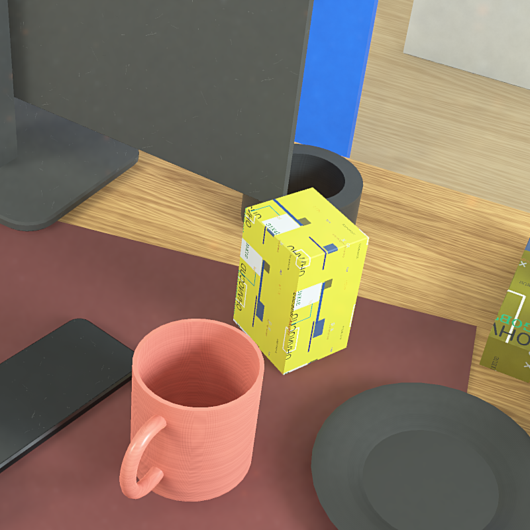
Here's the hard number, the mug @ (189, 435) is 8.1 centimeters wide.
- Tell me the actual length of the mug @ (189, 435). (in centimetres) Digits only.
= 12.3
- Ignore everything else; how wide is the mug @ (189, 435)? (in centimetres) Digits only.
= 8.1
